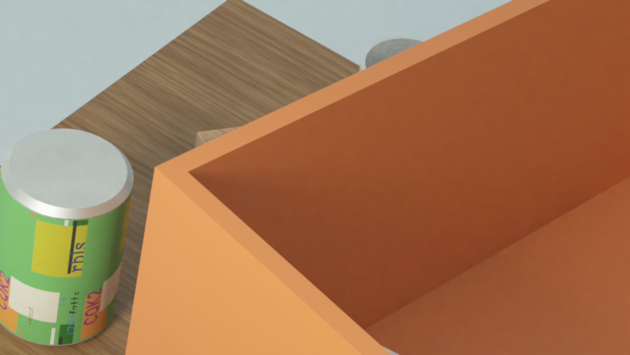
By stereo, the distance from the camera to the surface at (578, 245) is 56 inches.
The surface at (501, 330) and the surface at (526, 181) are 4 inches apart.
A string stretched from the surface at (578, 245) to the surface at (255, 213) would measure 15 inches.
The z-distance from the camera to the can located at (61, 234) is 47 inches.
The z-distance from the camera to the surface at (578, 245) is 56 inches.
